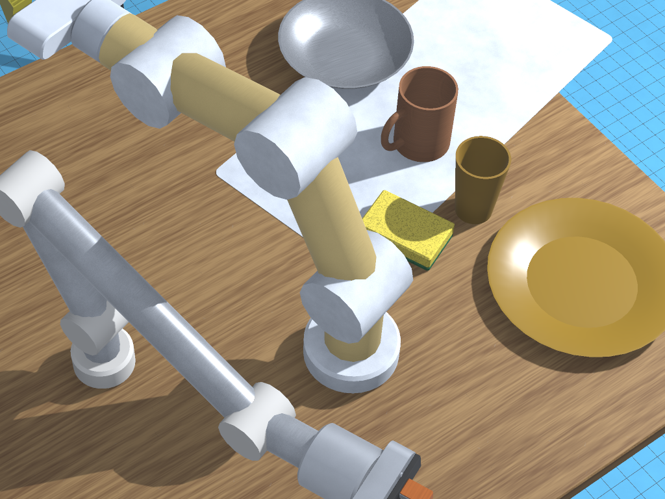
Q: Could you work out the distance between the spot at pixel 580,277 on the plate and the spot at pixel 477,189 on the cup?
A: 0.17 meters
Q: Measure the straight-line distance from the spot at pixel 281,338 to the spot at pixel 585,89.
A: 1.57 meters
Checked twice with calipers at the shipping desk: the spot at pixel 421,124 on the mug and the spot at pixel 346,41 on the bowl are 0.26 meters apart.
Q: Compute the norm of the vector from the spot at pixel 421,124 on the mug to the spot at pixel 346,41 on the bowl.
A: 0.26 meters
